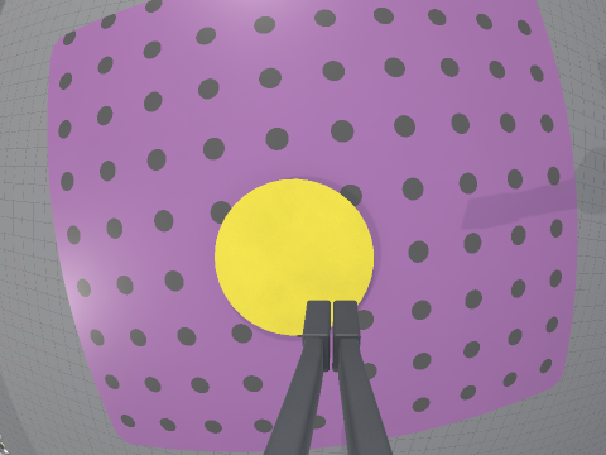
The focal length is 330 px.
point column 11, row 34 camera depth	6.9 inches
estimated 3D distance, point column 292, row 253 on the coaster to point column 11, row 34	12.7 inches
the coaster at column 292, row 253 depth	7.4 inches
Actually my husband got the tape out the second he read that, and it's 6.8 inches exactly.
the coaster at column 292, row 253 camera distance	6.8 inches
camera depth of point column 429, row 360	7.2 inches
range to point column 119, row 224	6.9 inches
